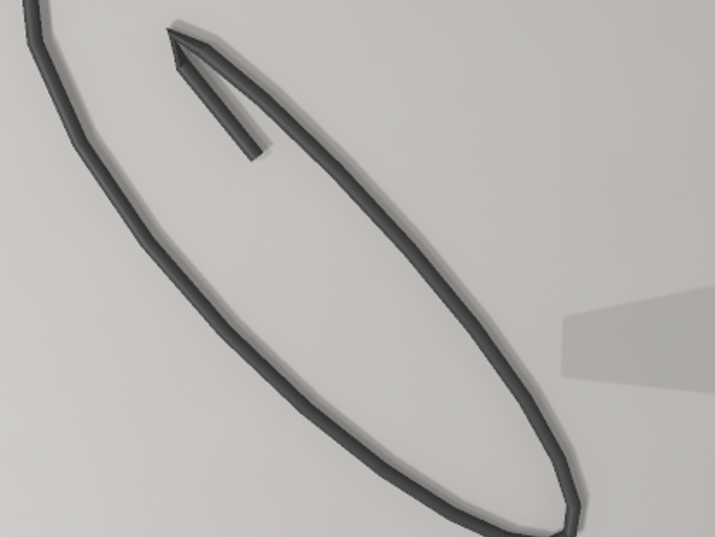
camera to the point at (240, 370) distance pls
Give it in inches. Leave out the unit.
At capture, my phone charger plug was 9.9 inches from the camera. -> 11.1
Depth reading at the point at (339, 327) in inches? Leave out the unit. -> 11.1
